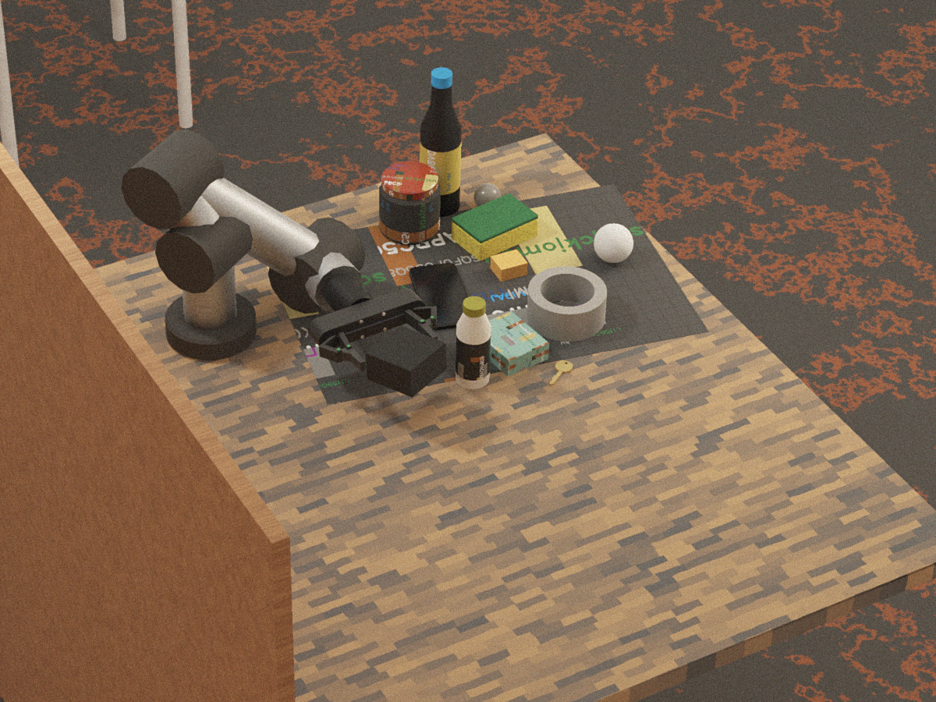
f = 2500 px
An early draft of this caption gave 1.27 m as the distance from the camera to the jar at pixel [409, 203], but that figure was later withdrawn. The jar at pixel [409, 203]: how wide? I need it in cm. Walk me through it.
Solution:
Depth ≈ 360.6 cm
Edges: (379, 203), (439, 203)
Apparent span = 439 − 379 = 60 px
Real span = depth × apparent span / focal length = 360.6 × 60 / 2500 = 8.7 cm
